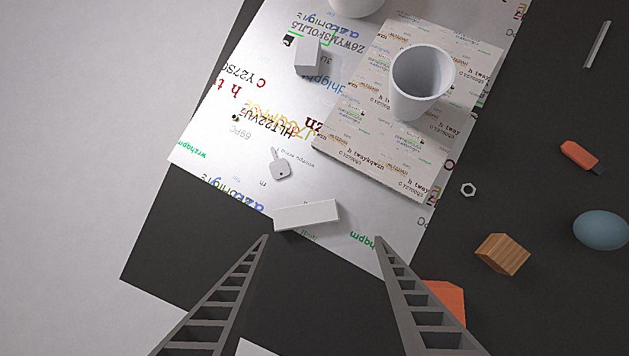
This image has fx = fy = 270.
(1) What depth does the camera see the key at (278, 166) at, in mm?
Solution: 377 mm.
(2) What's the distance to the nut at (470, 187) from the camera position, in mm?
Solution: 337 mm.
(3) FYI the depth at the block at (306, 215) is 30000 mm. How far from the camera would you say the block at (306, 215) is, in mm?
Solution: I think there's been a mix-up: it looks like 339 mm, not 30000 mm.
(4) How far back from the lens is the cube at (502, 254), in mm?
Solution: 293 mm.
